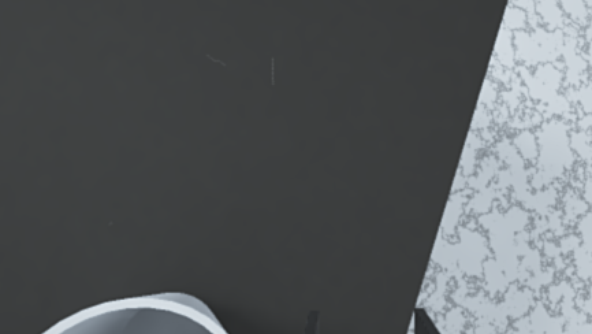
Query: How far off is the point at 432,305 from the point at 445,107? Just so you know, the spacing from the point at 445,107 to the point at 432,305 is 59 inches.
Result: Straight-line distance, the point at 445,107 to the point at 432,305: 59 inches.
